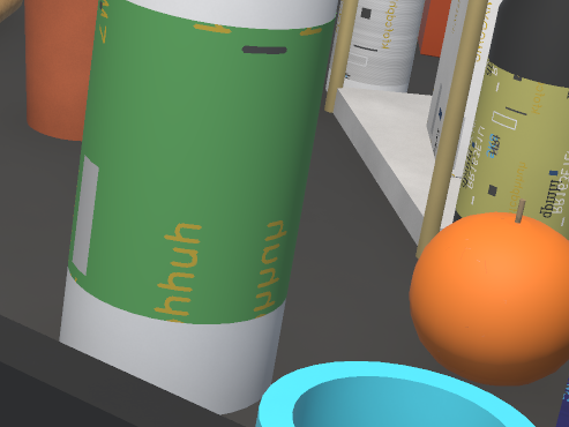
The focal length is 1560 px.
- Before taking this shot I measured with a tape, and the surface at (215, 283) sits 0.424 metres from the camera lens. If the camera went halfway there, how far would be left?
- 0.212 metres.
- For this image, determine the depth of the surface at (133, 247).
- 0.421 metres.
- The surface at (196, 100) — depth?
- 0.403 metres.
